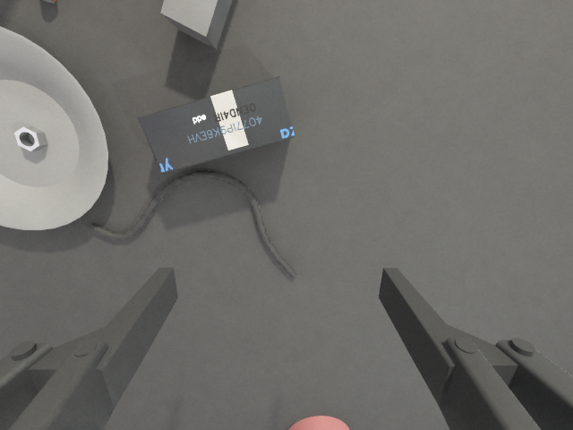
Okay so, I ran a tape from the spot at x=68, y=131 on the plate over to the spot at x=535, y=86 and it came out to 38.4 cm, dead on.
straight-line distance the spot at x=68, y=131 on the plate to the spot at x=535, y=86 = 38.4 cm
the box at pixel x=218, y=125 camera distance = 17.8 cm
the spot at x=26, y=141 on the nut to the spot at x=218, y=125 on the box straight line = 16.4 cm
